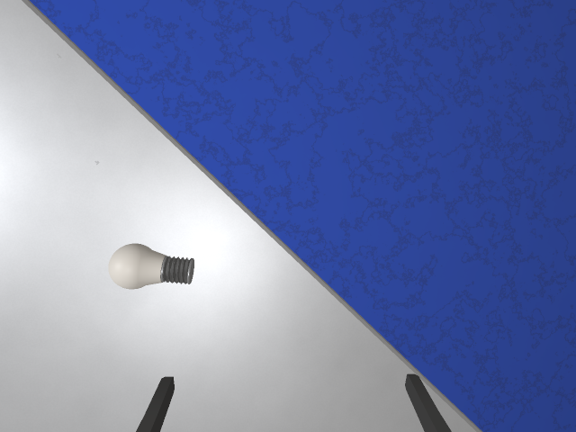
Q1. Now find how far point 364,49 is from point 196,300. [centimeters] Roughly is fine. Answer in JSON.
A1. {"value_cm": 80}

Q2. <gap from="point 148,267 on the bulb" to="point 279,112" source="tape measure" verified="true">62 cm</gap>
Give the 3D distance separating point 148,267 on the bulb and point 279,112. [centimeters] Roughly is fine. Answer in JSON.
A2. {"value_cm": 62}

